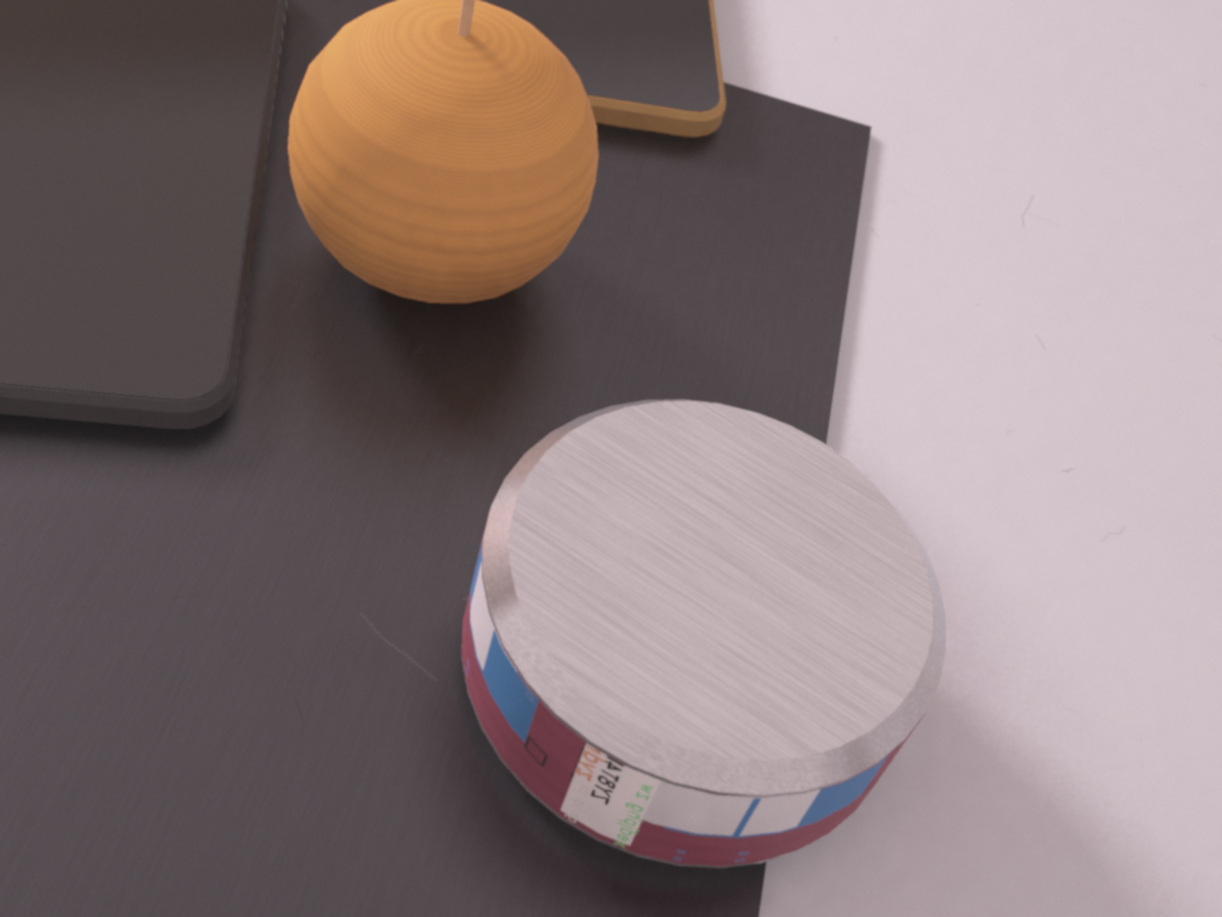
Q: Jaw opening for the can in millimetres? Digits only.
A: 80
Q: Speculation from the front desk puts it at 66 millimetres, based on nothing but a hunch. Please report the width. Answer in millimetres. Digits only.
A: 80
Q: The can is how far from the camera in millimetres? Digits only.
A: 259
